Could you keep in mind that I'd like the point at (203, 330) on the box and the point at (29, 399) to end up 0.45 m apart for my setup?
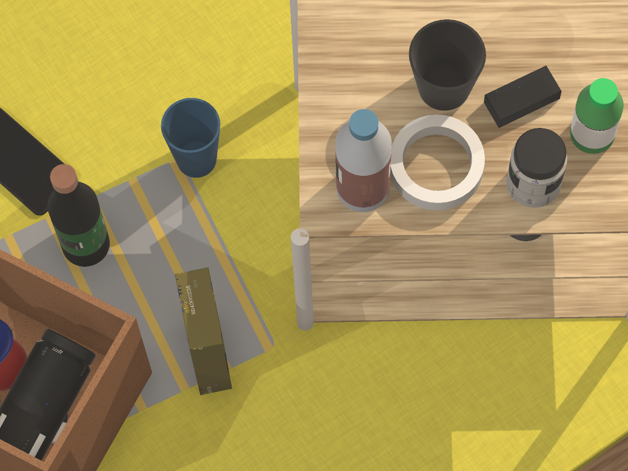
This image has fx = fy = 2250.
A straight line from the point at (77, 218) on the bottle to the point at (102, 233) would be 0.09 m long.
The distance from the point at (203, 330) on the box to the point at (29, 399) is 0.22 m.
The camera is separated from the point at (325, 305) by 2.75 m.
